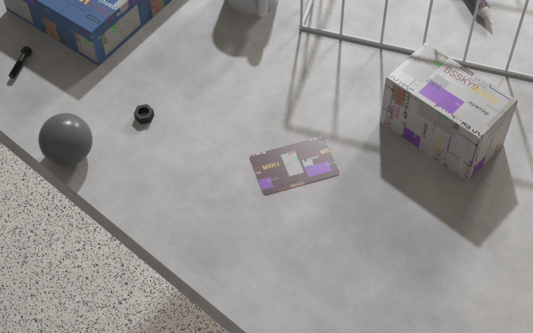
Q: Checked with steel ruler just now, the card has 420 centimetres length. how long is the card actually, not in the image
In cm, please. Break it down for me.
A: 420 centimetres can't be right, so I'll go by the picture.
Depth ≈ 101.0 cm
Edges: (256, 175), (331, 154)
Size in pixels = sqrt((331 - 256)^2 + (175 - 154)^2) = 78 px
Focal length ≈ 940 px
Physical size = depth * size in pixels / focal length = 101.0 * 78 / 940 = 8.4 cm
